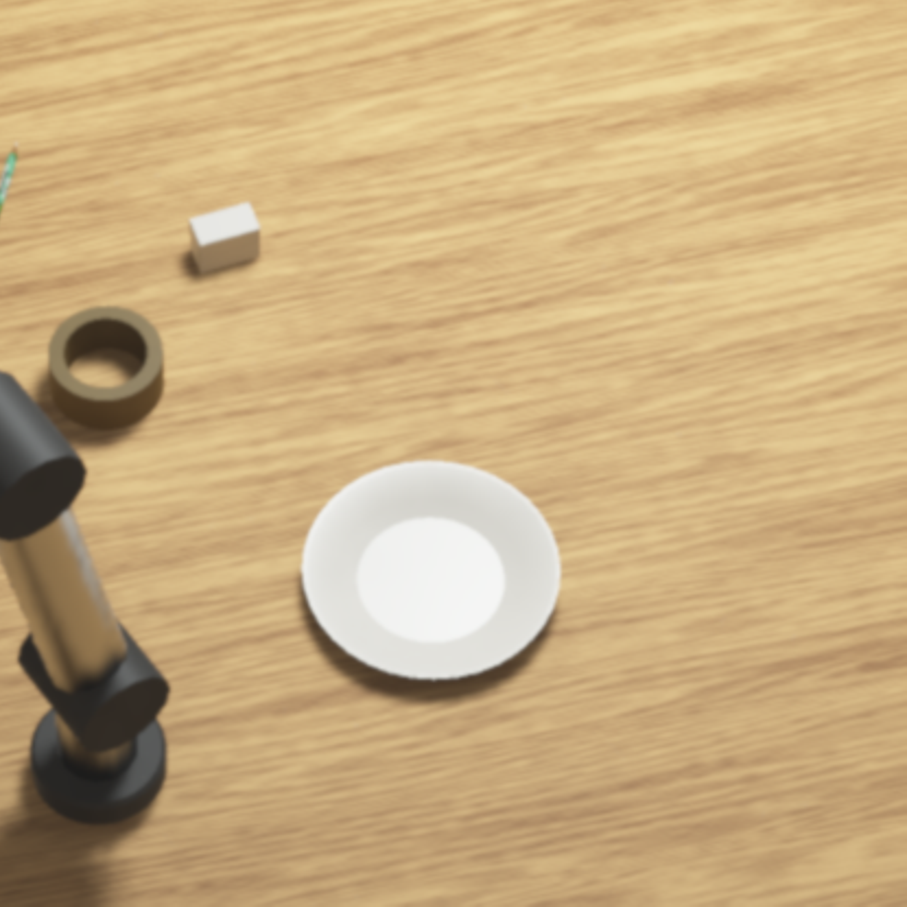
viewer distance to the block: 4.45 meters
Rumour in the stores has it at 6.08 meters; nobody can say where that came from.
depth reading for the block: 4.45 meters
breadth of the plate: 0.22 meters
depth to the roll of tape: 4.42 meters
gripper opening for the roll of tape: 0.1 meters
